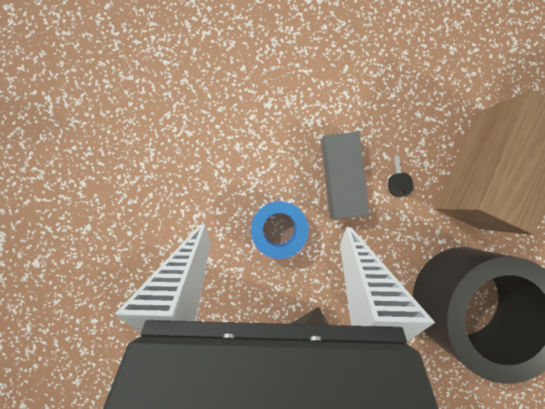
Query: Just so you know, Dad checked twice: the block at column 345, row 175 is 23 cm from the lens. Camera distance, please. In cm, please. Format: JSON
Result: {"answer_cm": 23}
